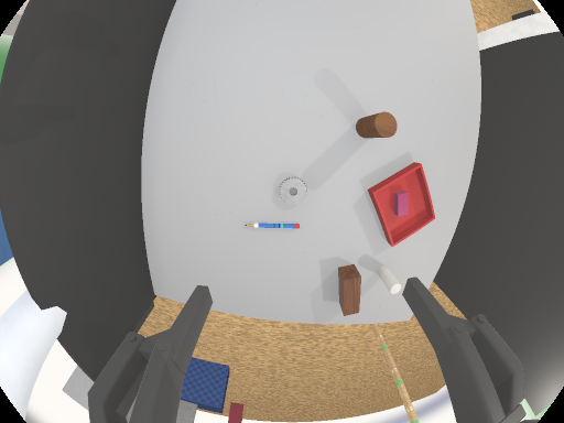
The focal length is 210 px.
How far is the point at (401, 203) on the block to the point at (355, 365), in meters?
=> ~2.233 meters
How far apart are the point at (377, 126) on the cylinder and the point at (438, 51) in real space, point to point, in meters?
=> ~0.312 meters
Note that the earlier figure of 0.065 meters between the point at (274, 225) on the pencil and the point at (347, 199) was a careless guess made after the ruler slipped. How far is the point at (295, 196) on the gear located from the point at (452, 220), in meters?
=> ~0.392 meters
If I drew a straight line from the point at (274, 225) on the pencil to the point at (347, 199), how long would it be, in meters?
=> ~0.14 meters
